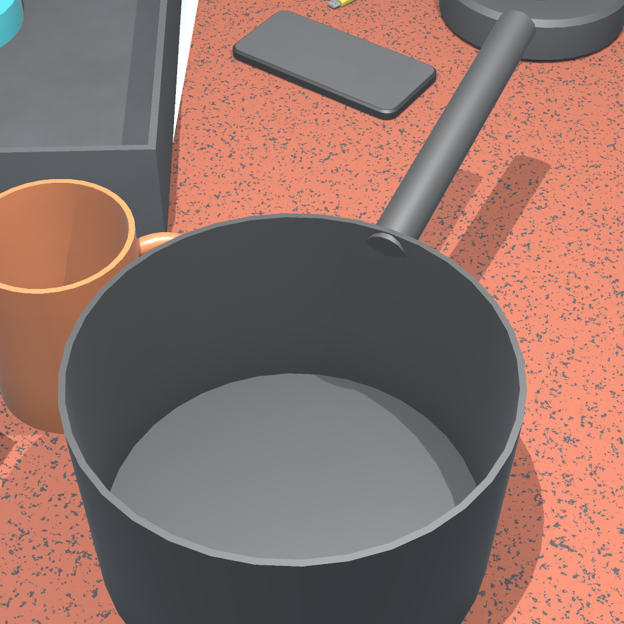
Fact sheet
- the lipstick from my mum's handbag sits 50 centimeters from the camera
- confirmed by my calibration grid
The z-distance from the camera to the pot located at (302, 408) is 64.7 centimeters.
